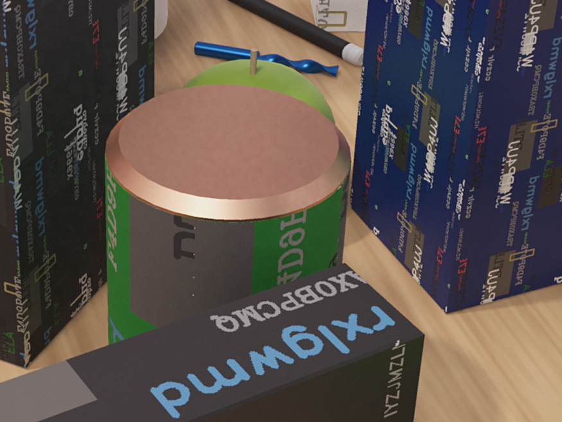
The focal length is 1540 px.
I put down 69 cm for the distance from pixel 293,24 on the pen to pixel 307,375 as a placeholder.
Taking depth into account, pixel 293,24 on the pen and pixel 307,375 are 38 cm apart.
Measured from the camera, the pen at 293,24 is 75.2 cm away.
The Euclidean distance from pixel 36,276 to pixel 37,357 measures 3.4 cm.
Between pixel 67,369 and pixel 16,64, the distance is 12.2 cm.
